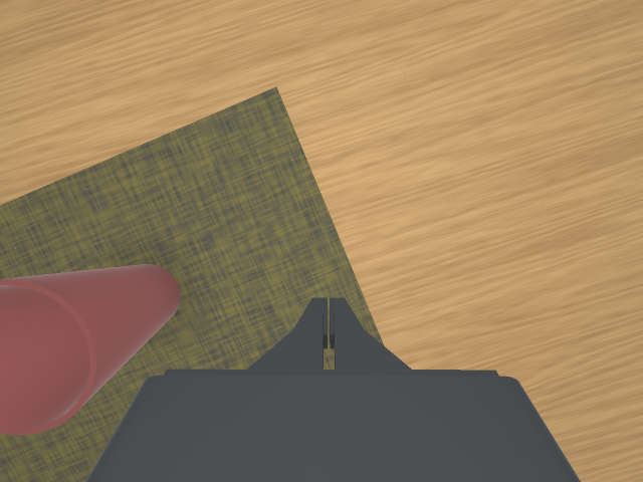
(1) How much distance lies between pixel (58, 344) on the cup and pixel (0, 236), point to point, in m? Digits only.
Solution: 0.133
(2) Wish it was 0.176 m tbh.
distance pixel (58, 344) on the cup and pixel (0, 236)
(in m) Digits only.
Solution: 0.133
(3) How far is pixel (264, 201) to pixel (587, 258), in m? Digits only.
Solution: 0.292
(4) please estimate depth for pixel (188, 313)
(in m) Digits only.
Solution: 0.249
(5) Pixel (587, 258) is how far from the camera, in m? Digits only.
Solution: 0.253
